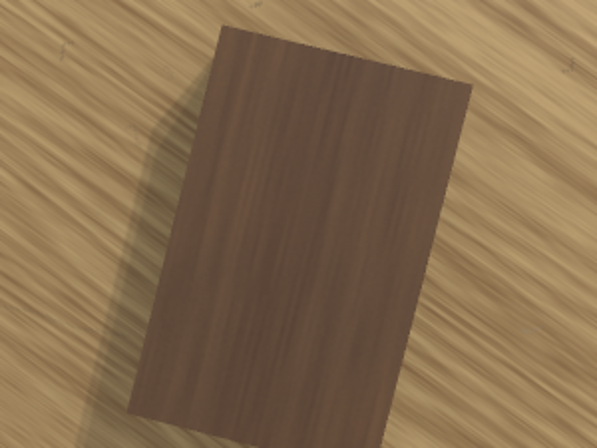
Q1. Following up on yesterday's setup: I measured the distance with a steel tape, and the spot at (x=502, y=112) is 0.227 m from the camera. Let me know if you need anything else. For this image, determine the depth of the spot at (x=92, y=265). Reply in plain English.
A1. 0.224 m from the camera.

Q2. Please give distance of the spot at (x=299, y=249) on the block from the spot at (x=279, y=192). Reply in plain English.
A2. Straight line: 0.012 m.

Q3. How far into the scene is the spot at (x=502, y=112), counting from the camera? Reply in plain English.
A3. According to the information above, 0.227 m.

